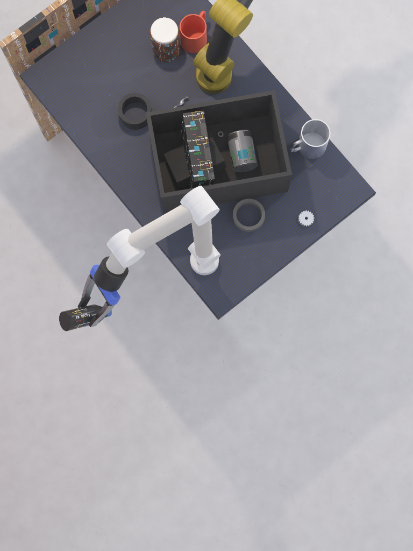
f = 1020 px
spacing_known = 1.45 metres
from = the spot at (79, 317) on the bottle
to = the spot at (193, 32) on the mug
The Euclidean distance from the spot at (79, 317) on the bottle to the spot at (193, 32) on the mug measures 1.45 metres.
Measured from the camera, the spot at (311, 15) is 5.18 metres away.
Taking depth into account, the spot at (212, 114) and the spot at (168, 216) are 0.95 metres apart.
